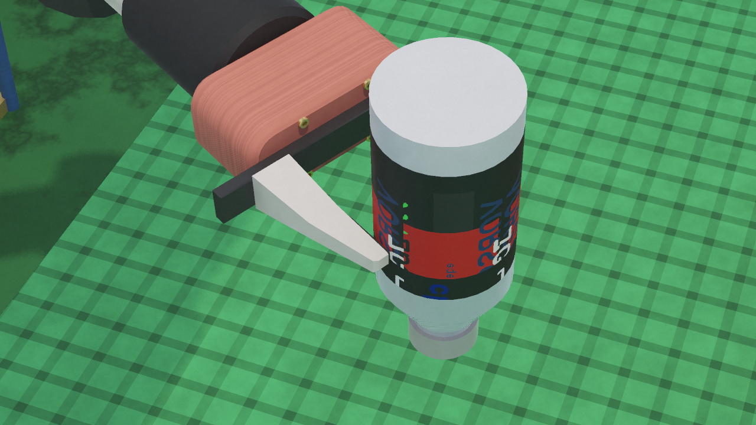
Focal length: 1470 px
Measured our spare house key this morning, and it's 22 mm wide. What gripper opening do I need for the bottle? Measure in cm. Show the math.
Distance from the camera ≈ 54.9 cm
Endpoints: (372, 198), (519, 198)
Size in pixels = 519 - 372 = 147 px
True size = distance from the camera * size in pixels / focal length = 54.9 * 147 / 1470 = 5.5 cm
